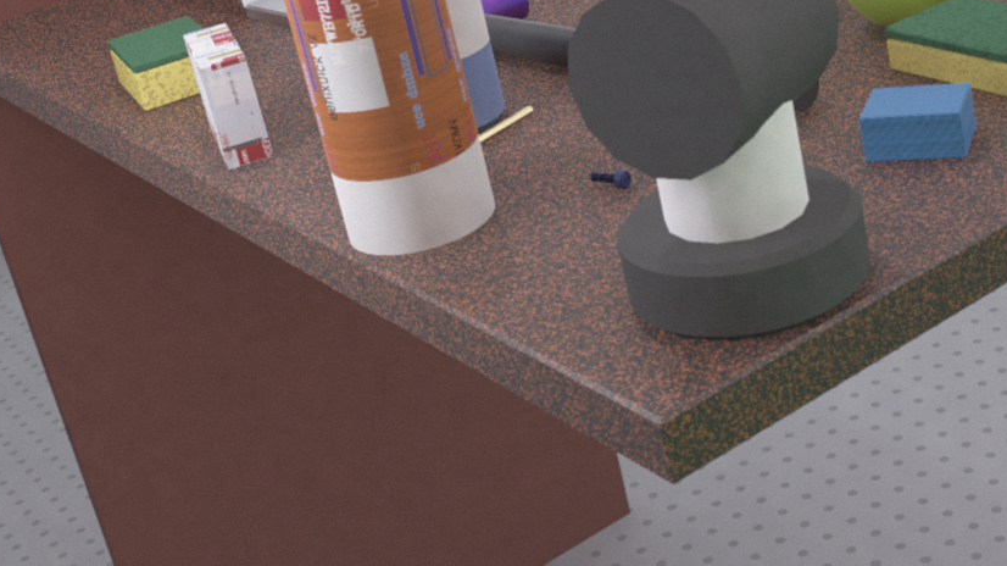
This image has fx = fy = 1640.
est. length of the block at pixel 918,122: 5.4 centimetres
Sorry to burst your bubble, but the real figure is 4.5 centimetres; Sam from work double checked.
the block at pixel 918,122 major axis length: 4.5 centimetres
